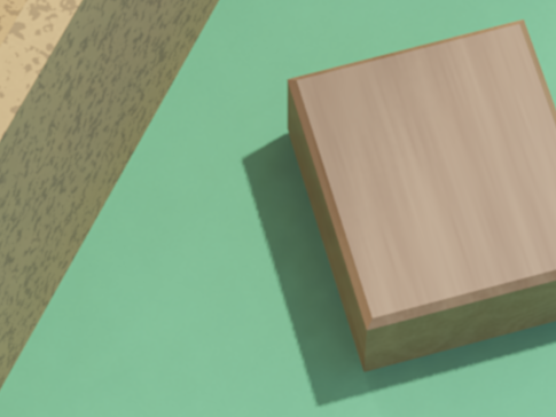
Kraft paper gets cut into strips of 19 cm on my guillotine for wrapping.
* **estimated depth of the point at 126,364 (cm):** 49
